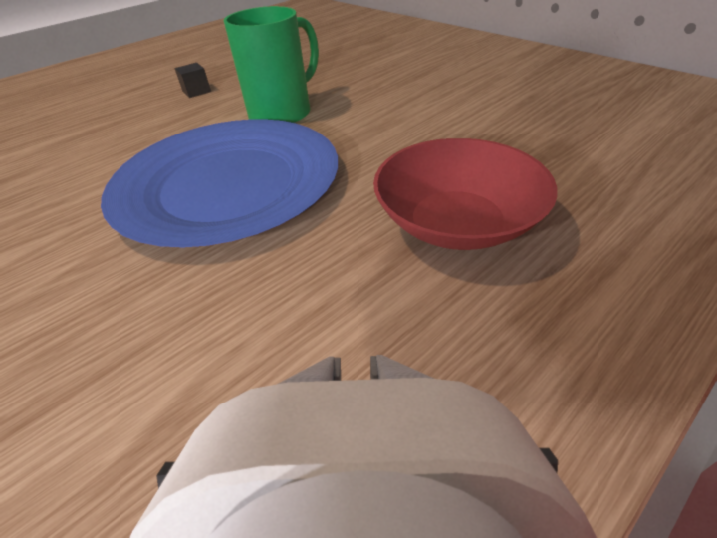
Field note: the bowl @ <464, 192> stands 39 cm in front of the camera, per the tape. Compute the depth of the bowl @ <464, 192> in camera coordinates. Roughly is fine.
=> The camera is 39 cm from the bowl @ <464, 192>.
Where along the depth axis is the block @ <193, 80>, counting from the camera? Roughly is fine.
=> The depth is 60 cm.
